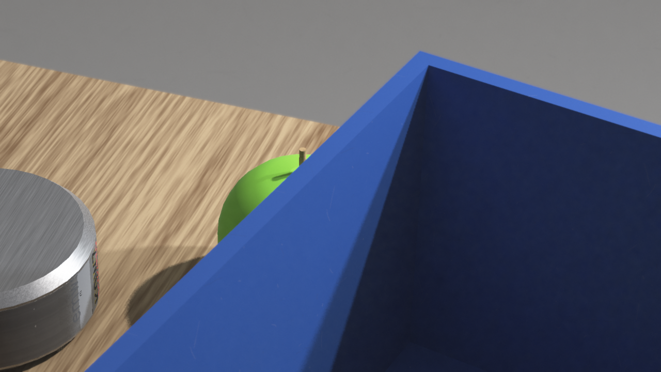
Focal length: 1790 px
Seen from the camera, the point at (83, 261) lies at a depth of 25 in.
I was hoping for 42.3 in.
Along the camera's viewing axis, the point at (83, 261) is 25 in out.
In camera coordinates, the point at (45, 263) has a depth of 24.7 in.
